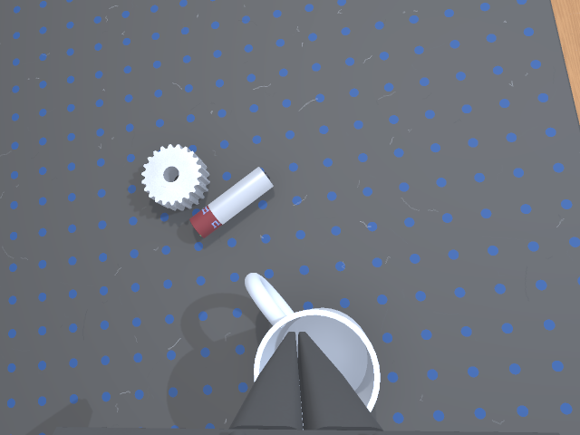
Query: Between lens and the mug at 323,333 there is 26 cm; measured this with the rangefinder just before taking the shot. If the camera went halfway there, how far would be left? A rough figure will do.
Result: 13 cm
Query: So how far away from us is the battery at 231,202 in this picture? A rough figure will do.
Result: around 27 cm
